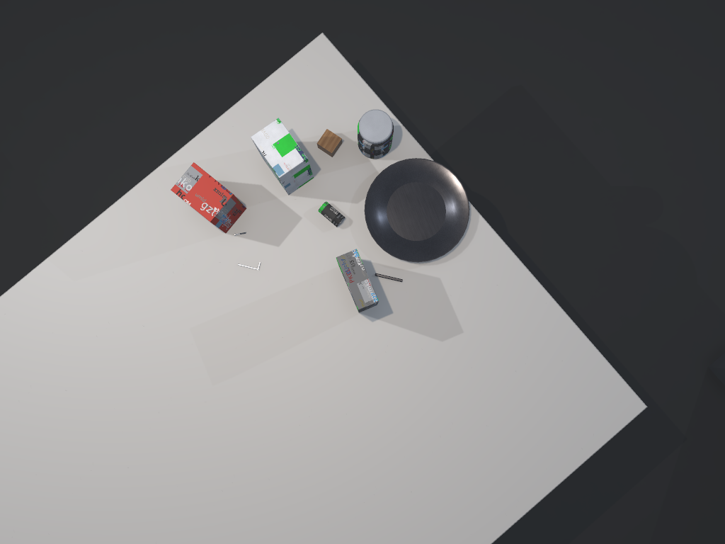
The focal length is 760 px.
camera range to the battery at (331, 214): 4.9 feet.
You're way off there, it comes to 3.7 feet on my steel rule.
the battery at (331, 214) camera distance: 3.7 feet.
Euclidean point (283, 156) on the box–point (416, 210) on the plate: 0.8 feet.
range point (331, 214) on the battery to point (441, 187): 0.6 feet.
